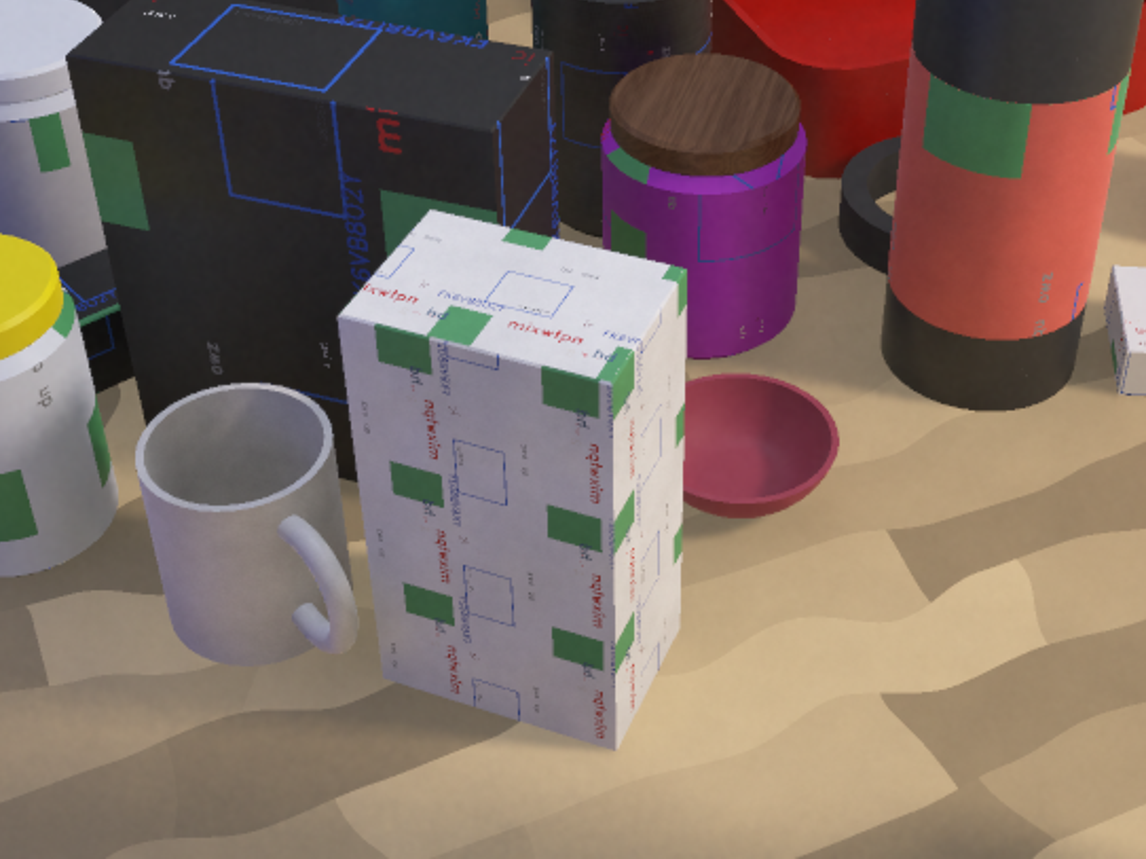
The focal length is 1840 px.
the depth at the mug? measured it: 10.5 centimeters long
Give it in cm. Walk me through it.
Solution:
Actual size: about 10.5 cm, as given
Opposite edges: (224, 385), (267, 663)
Apparent size = sqrt((267 - 224)^2 + (663 - 385)^2) = 281 px
Depth = focal length * actual size / apparent size = 1840 * 10.5 / 281 = 68.8 cm
